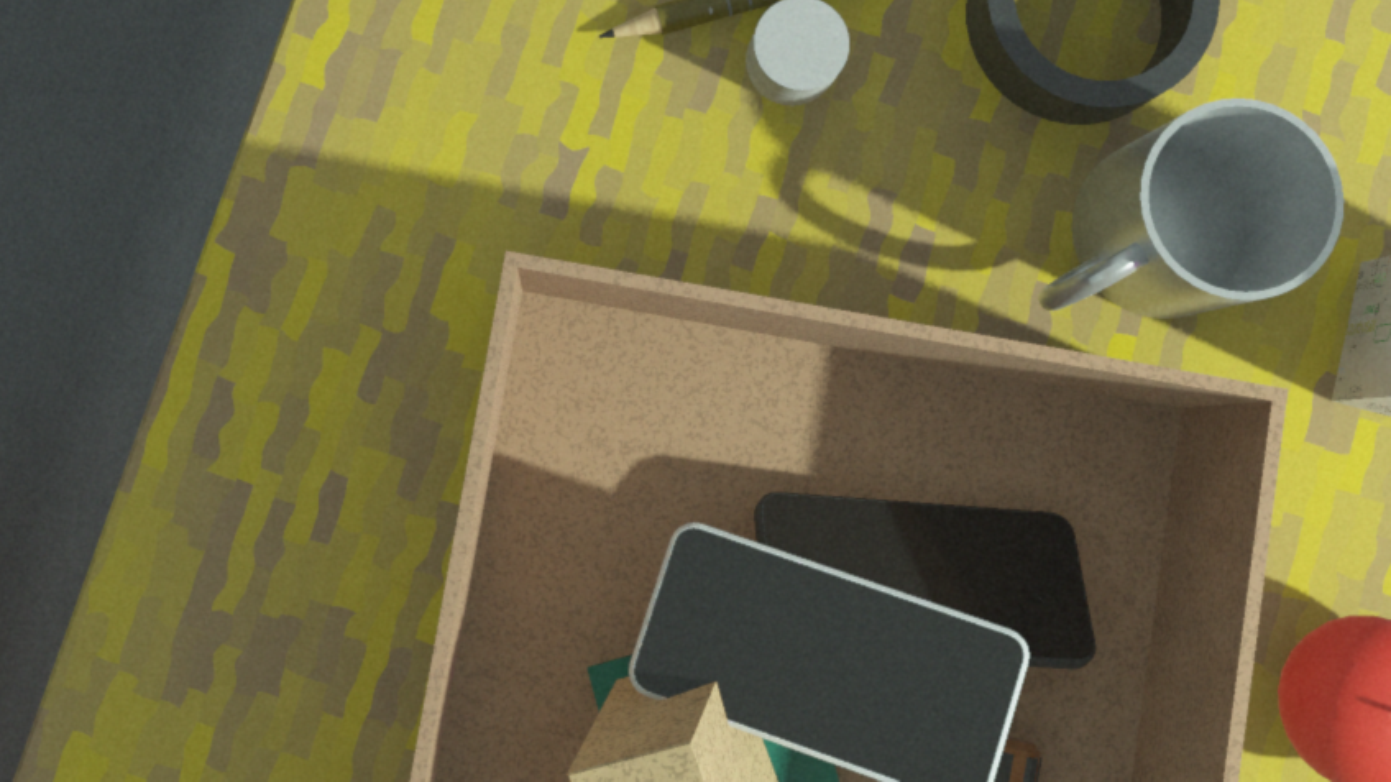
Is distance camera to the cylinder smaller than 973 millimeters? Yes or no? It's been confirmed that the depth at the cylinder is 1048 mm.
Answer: No
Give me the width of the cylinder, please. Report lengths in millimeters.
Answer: Roughly 46 millimeters
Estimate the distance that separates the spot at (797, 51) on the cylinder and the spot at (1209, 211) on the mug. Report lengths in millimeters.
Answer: Roughly 230 millimeters
